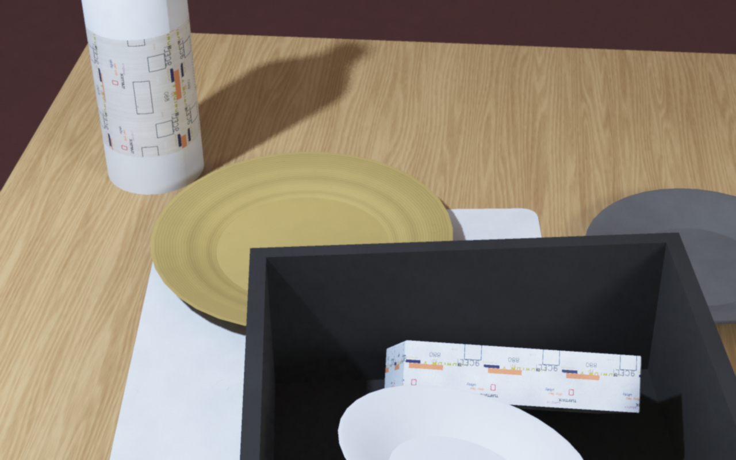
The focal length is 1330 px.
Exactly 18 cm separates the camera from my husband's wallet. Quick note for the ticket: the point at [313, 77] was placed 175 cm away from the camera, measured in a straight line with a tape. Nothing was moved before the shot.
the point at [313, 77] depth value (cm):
175
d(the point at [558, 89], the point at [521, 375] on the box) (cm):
69.5
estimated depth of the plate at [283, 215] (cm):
148.5
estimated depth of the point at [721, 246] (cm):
142.9
